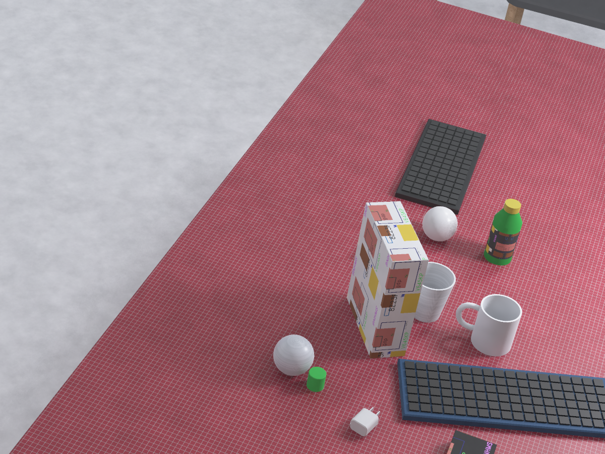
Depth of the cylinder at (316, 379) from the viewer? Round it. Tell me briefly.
About 2m from the camera.
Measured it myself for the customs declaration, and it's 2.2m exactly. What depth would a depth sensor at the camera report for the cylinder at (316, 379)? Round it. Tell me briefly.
2.2m.
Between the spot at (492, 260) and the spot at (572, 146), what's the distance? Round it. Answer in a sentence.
I get 0.6m.
